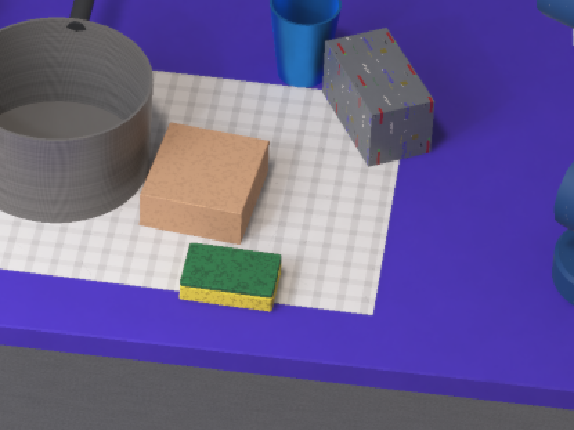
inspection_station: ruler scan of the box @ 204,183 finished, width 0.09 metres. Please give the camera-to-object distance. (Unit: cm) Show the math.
Real span = 9.0 cm (as stated)
Edge pixels: (150, 172), (258, 193)
Span in the image = sqrt((258 - 150)**2 + (193 - 172)**2) = 110 px
Focal length ~ 3460 px
Depth = focal length * real span / span in the image = 3460 * 9.0 / 110 = 283.1 cm
